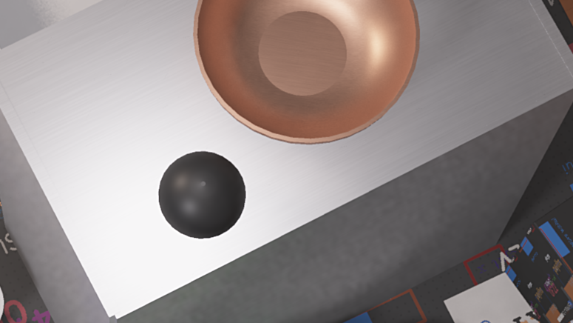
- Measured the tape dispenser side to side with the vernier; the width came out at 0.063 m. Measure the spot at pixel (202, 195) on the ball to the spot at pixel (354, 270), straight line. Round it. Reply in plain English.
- The vector from the spot at pixel (202, 195) on the ball to the spot at pixel (354, 270) has a length of 0.4 m.
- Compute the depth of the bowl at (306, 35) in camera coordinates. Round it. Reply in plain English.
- Relative to the camera, the bowl at (306, 35) sits at a depth of 2.1 m.
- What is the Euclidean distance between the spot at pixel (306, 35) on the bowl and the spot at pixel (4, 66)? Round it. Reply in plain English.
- The spot at pixel (306, 35) on the bowl and the spot at pixel (4, 66) are 0.2 m apart.
